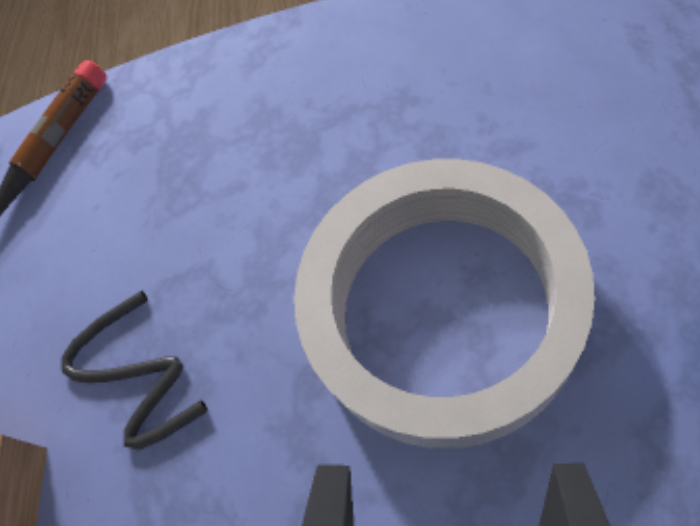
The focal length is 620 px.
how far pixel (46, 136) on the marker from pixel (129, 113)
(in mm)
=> 45
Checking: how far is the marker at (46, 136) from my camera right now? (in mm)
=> 290
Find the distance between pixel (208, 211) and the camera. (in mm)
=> 265
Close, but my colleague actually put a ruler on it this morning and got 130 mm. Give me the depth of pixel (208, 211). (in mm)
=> 130
